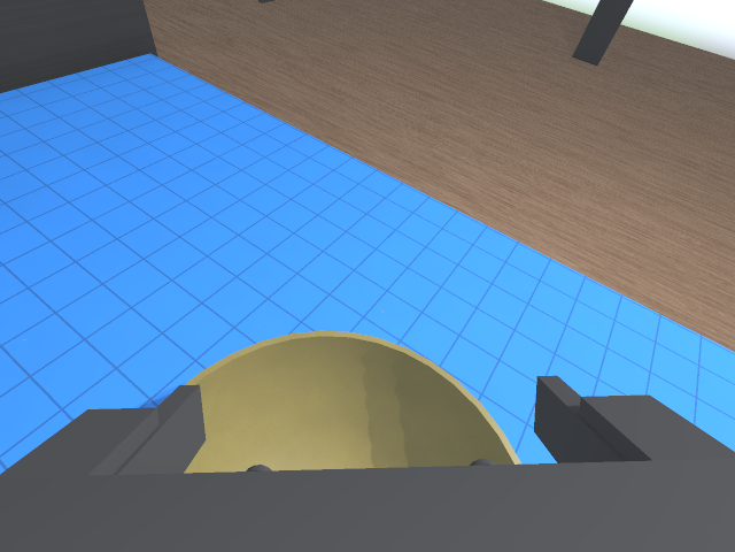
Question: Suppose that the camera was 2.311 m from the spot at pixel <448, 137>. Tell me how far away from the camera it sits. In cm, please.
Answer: 231.1 centimeters

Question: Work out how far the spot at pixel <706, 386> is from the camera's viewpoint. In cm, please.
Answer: 36.4 centimeters

